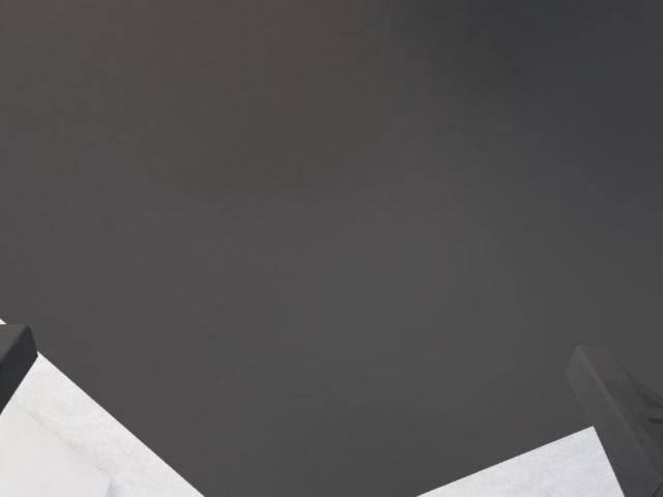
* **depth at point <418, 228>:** 177 mm
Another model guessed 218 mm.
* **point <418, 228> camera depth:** 177 mm
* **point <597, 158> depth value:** 169 mm
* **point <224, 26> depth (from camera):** 141 mm
